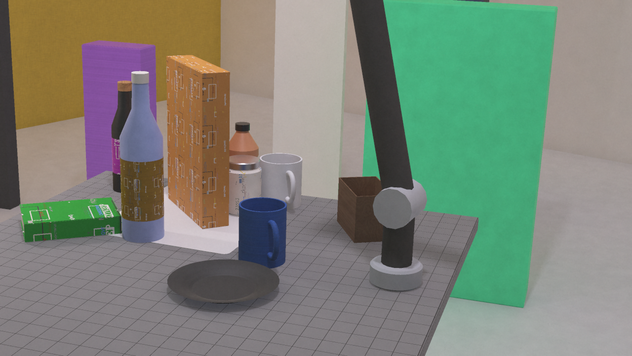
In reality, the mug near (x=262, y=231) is 0.08 metres wide.
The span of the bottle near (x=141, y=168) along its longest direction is 0.31 metres.
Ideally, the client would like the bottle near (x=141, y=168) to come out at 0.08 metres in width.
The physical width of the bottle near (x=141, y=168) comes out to 0.07 metres.
